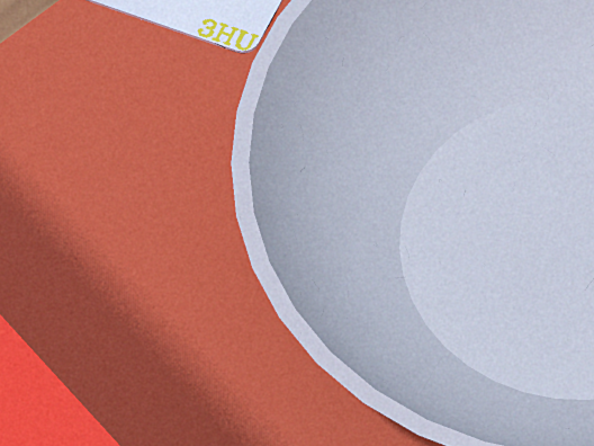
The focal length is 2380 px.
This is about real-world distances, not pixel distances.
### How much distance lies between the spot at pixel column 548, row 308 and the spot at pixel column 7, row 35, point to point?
4.8 inches

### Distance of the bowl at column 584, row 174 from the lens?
17.2 inches

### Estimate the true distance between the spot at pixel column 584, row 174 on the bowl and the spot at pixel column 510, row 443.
2.6 inches

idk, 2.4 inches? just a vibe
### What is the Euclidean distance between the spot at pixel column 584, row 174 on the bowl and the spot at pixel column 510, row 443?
2.6 inches

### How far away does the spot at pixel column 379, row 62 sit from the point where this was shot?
17.2 inches

